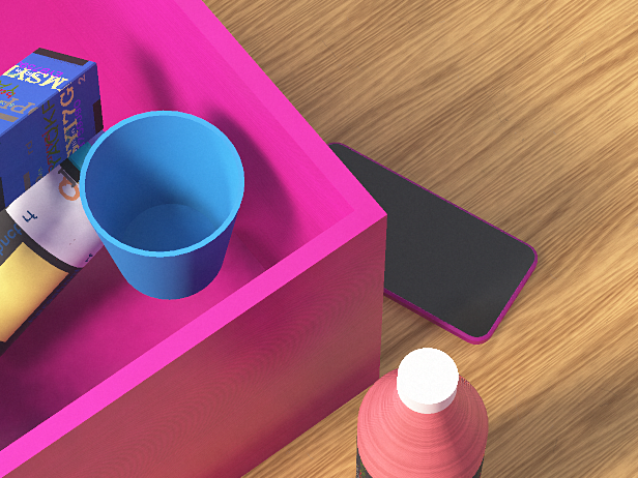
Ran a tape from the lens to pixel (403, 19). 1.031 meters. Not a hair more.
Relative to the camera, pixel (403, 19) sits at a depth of 1.031 meters.
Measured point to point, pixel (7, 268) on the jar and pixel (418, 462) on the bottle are 0.204 meters apart.
